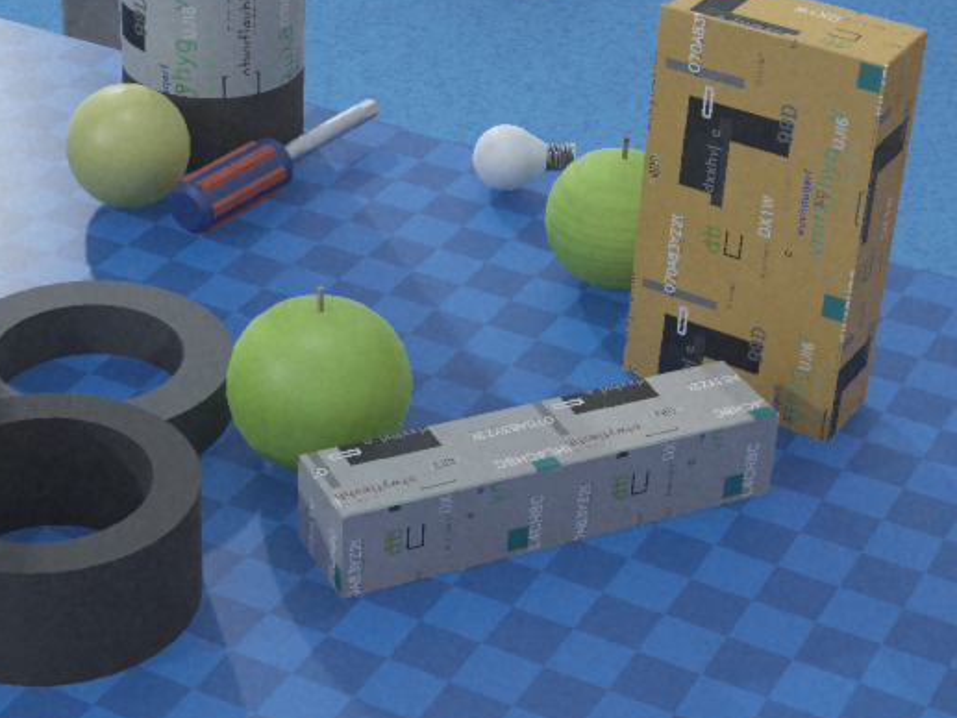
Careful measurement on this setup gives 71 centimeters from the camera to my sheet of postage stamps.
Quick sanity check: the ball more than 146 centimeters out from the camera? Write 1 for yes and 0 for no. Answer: 0
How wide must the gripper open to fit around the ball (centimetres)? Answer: 6 centimeters
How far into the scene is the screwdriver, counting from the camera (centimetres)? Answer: 105 centimeters
